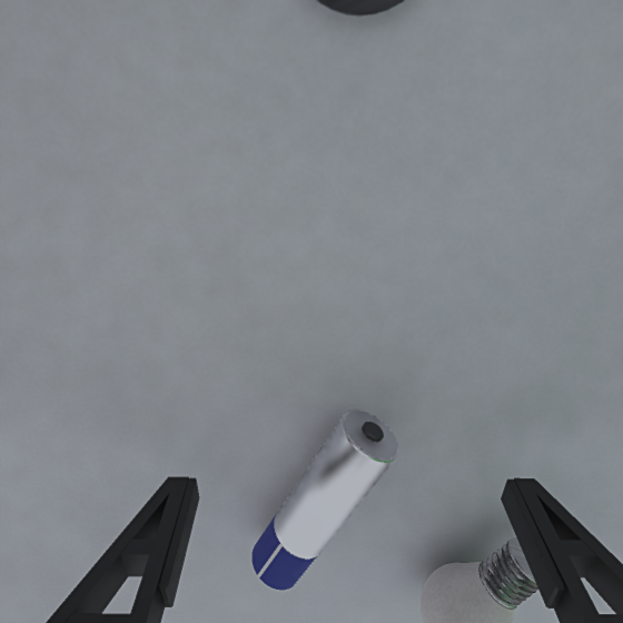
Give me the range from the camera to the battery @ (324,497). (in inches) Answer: Around 3.9 in.
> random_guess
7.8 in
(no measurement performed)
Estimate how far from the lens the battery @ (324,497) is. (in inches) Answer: Around 3.9 in.
